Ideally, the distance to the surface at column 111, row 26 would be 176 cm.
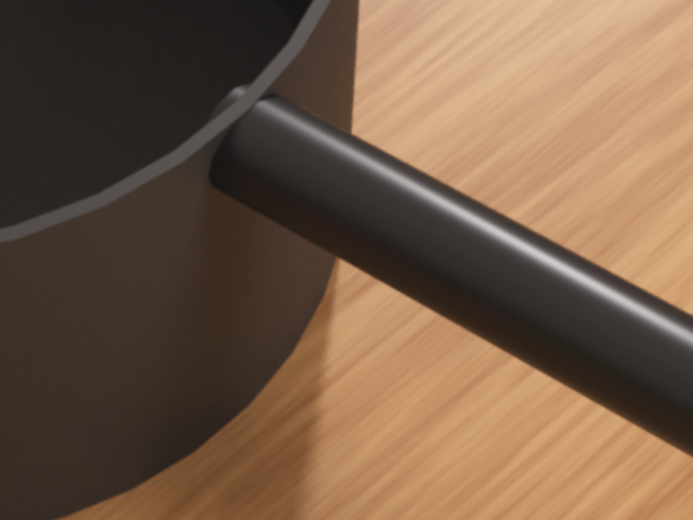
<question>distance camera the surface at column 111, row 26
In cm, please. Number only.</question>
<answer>69.8</answer>
